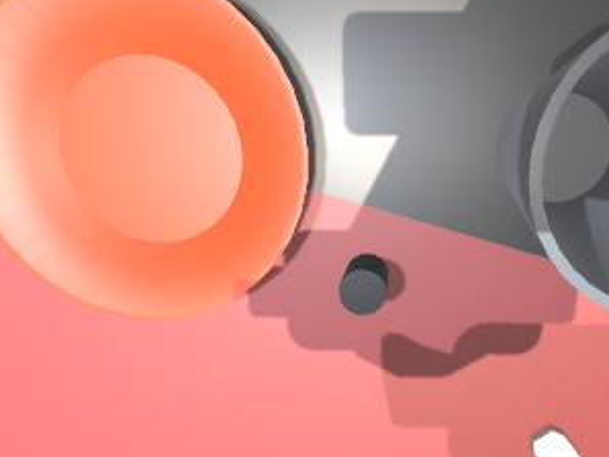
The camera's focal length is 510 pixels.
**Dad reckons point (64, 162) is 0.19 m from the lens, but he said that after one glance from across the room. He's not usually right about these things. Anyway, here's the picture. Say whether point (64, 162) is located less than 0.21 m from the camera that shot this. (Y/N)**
N

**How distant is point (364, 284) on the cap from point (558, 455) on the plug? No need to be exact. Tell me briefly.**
~0.14 m

